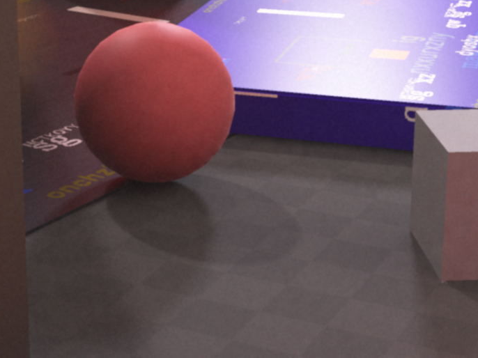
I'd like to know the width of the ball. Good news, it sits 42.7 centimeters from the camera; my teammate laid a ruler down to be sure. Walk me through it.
Distance ≈ 42.7 cm, as given
Endpoints: (97, 45), (210, 158)
Size in the image = √((210 − 97)² + (158 − 45)²) = 160 px
Focal length ≈ 1330 px
Real size = distance × size in the image ÷ focal length = 42.7 × 160 ÷ 1330 = 5.1 cm
